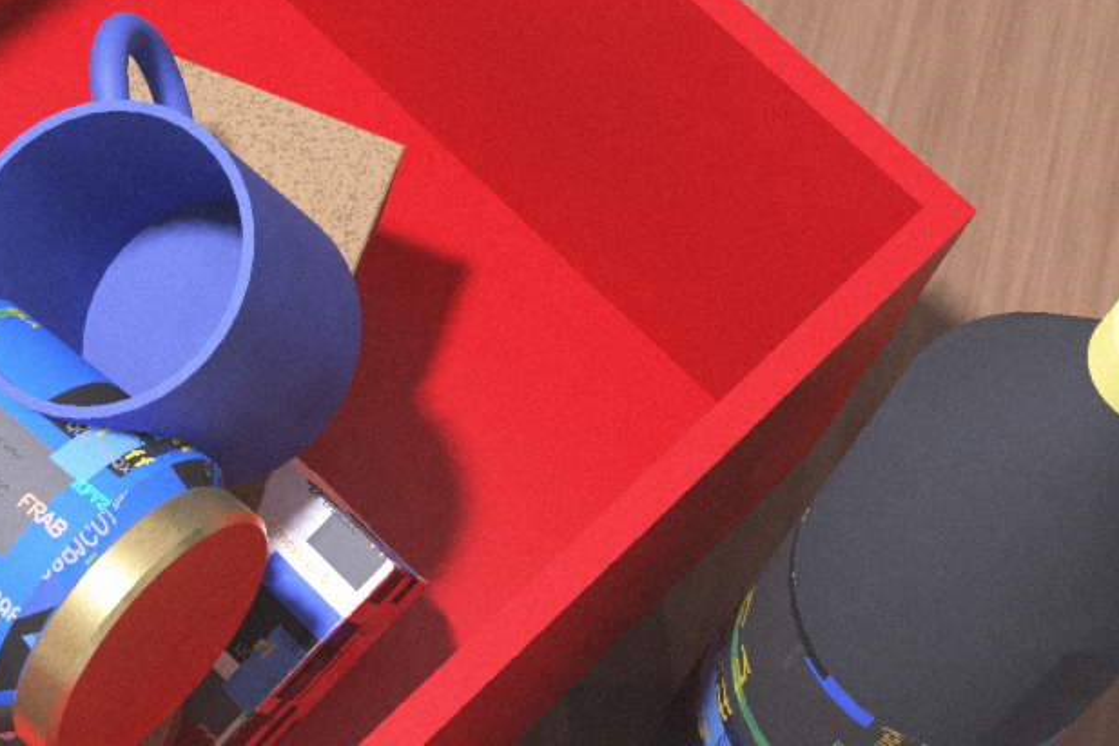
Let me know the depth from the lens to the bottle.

29 inches

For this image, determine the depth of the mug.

34.8 inches

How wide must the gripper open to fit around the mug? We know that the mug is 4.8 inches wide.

4.8 inches

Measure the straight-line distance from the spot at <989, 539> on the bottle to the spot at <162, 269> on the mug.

10.6 inches

